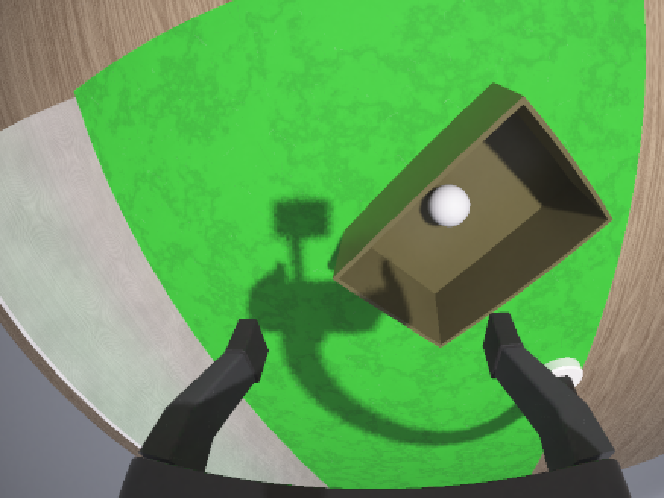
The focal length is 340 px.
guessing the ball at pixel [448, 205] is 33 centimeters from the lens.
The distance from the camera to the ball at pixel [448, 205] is 29 centimeters.
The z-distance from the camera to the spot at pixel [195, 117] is 32 centimeters.
